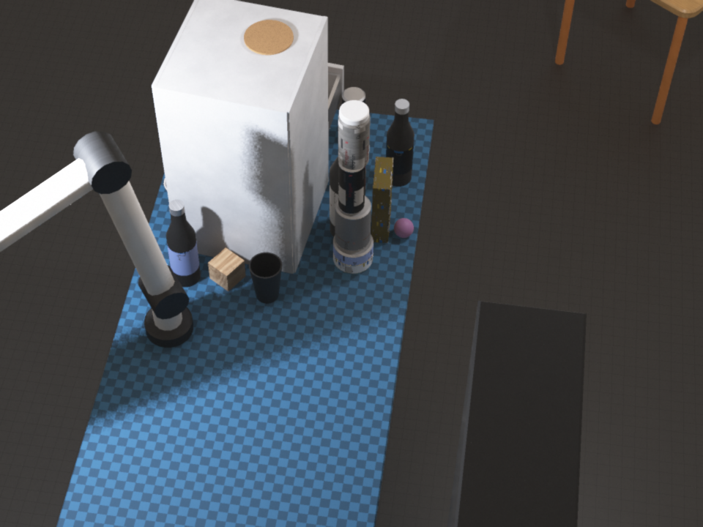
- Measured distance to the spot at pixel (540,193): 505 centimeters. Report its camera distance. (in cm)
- The depth is 505 centimeters.
